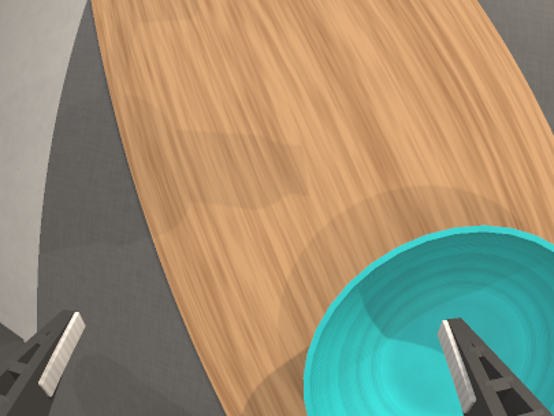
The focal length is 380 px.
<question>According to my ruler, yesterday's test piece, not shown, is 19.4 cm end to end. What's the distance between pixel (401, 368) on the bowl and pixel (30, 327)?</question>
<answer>169.3 cm</answer>
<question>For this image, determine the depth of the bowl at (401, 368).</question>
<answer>20.1 cm</answer>
